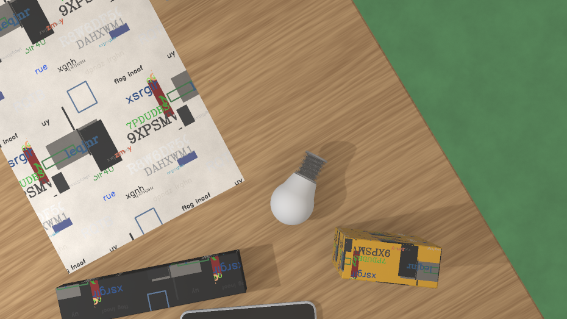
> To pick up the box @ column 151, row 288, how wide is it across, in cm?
4.4 centimetres
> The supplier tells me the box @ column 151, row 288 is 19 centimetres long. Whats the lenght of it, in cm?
19 centimetres
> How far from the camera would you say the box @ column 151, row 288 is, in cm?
97.2 centimetres
